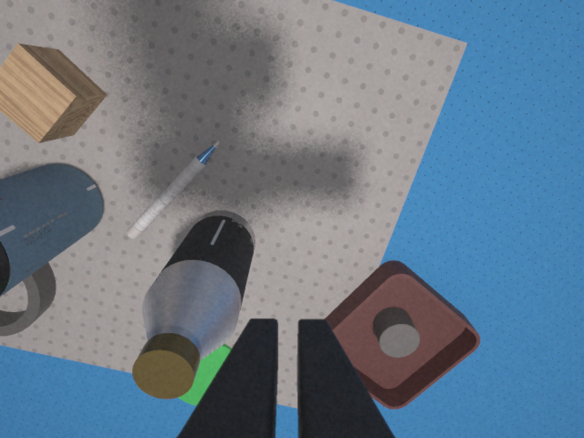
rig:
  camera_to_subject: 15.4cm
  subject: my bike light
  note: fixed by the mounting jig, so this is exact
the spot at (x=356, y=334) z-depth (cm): 36.8
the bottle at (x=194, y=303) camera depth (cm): 20.6
